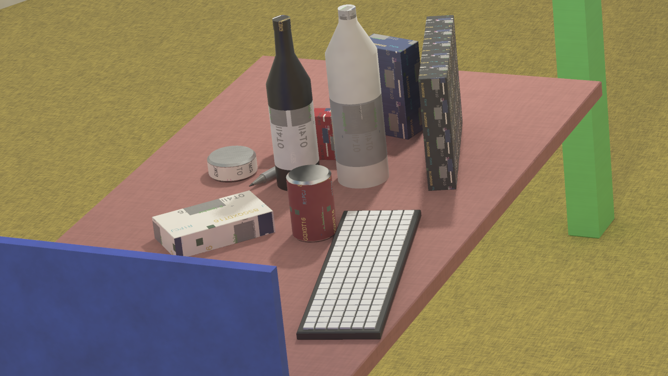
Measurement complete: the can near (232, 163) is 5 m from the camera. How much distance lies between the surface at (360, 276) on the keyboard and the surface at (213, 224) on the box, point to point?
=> 0.3 m
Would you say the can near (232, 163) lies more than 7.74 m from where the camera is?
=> no
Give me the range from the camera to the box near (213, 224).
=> It's 4.77 m away.
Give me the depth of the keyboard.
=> 4.6 m.
